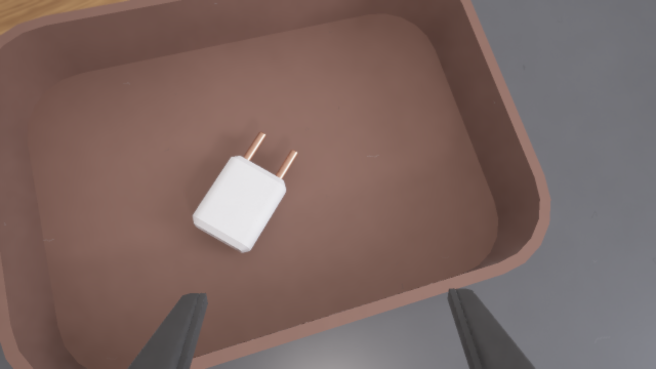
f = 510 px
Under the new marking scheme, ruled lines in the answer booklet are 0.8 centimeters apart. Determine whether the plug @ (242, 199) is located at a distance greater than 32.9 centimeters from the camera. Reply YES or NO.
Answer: NO
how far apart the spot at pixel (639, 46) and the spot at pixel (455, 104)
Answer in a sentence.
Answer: The distance is about 13.1 centimeters.
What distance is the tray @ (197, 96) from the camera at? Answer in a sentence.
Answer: The tray @ (197, 96) sits about 27.2 centimeters away.
